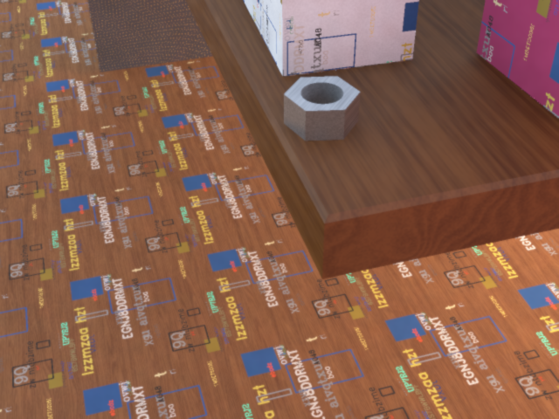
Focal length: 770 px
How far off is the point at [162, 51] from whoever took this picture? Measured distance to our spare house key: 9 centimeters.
Around 224 centimeters
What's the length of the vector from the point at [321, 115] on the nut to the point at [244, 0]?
Around 13.2 centimeters
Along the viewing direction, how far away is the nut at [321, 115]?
Around 28.8 centimeters
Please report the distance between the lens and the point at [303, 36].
Around 32.4 centimeters
